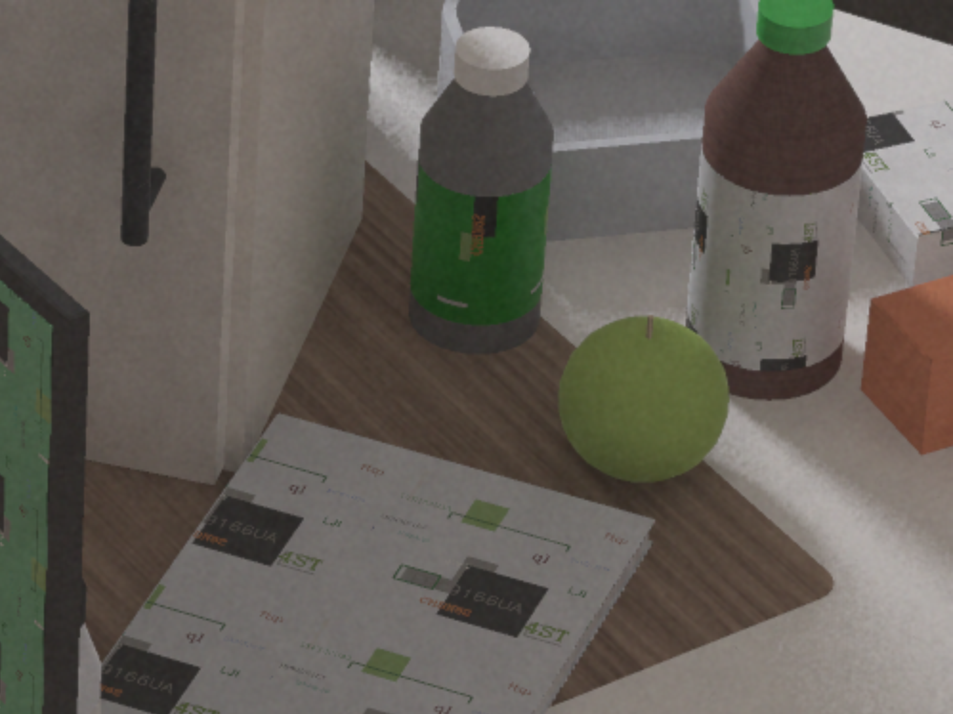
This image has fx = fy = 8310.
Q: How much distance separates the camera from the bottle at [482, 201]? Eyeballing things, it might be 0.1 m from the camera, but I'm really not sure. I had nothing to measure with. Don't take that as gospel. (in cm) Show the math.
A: Physical size ~ 5.3 cm
Opposite edges: (417, 186), (549, 195)
Apparent size = sqrt((549 - 417)**2 + (195 - 186)**2) = 132 px
Distance from the camera = focal length * physical size / apparent size = 8310 * 5.3 / 132 = 333.7 cm
